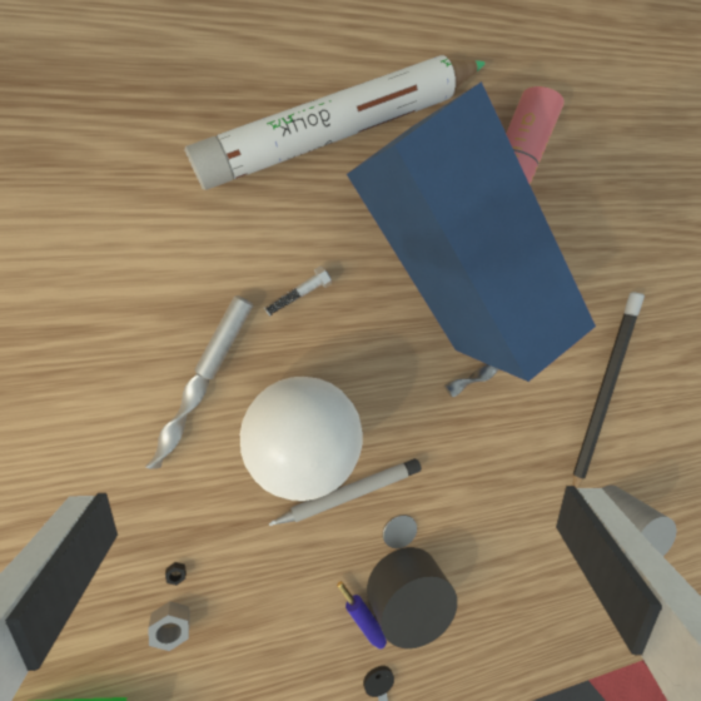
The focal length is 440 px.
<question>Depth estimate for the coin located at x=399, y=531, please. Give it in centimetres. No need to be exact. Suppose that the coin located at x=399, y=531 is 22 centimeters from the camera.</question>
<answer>22 centimeters</answer>
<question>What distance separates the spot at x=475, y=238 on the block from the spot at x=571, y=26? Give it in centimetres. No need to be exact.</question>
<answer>13 centimeters</answer>
